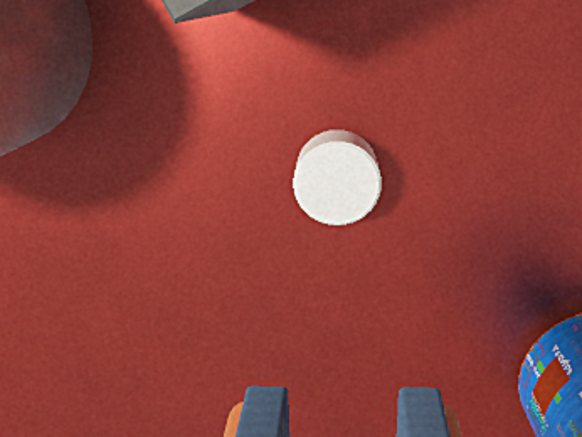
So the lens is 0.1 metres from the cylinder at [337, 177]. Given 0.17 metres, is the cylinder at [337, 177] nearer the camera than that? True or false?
True.
